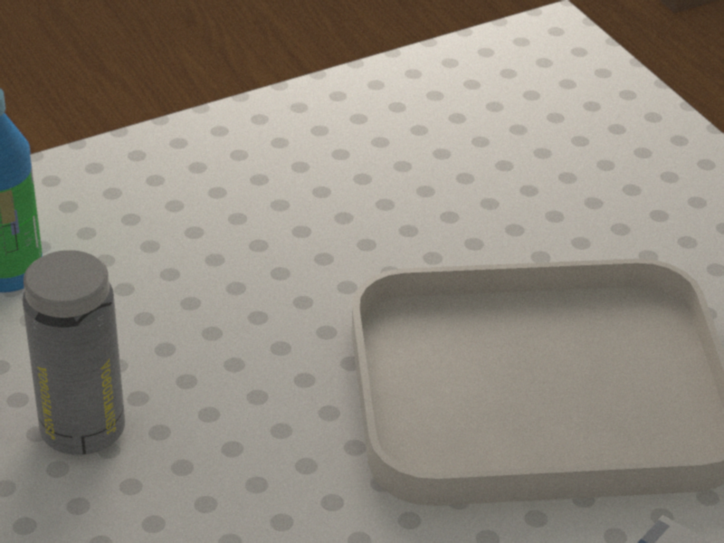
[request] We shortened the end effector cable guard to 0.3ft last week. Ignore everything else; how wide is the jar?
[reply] 0.2ft
